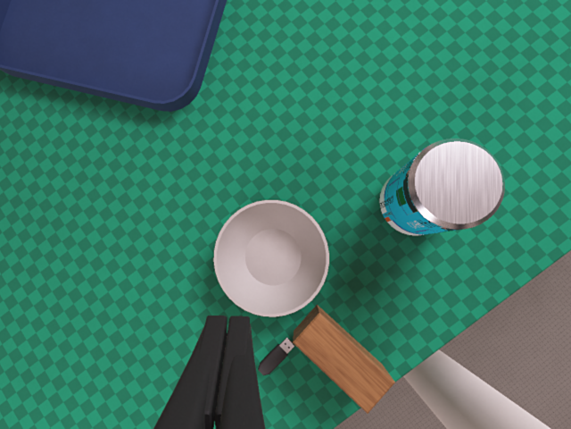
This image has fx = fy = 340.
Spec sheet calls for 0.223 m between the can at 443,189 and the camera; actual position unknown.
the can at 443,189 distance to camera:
0.281 m
